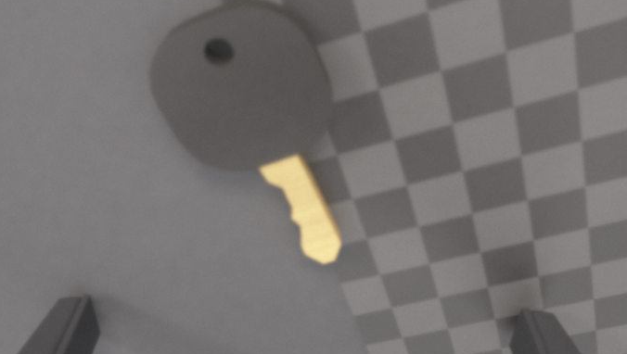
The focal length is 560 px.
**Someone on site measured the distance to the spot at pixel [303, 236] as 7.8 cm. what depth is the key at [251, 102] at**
6.6 cm

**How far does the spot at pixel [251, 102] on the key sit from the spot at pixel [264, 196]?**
1.7 cm

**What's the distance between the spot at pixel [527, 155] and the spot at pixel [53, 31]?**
6 cm

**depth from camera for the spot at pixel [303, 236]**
7.8 cm

